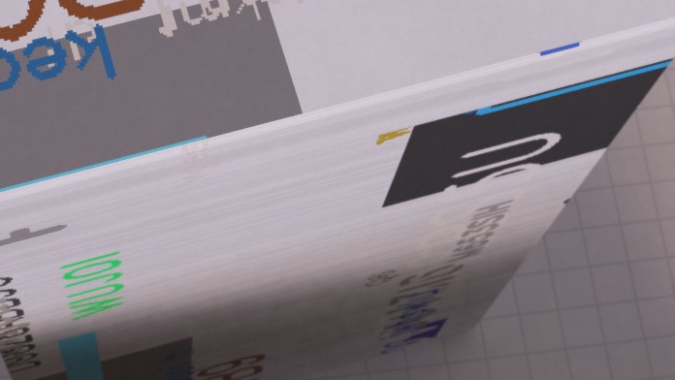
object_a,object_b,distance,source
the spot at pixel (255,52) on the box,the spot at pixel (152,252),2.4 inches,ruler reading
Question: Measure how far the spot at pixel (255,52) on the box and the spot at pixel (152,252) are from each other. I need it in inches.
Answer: 2.4 inches

